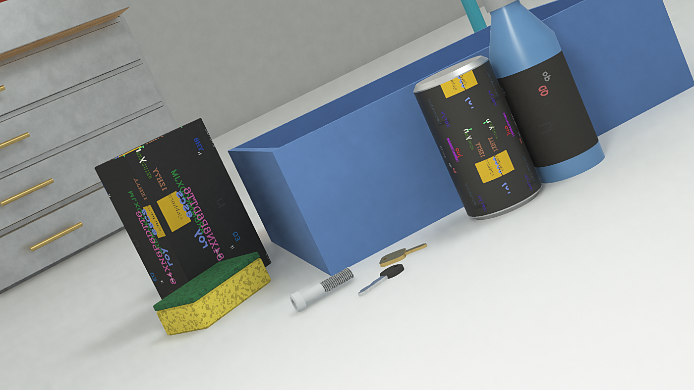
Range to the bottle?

717mm

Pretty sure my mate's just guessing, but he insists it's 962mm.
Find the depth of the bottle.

717mm

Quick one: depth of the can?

697mm

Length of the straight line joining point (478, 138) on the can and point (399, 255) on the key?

114mm

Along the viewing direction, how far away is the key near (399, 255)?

721mm

